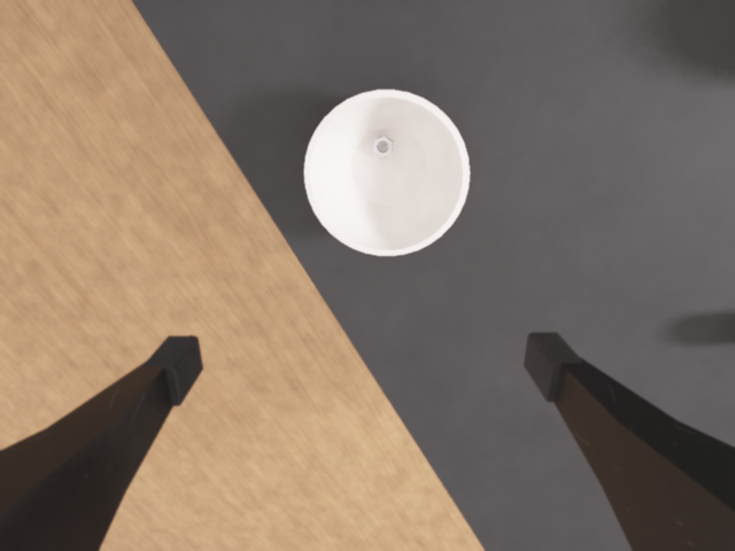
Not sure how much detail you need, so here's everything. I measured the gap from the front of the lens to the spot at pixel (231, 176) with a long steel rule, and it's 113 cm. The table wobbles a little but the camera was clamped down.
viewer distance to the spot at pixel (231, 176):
113 cm
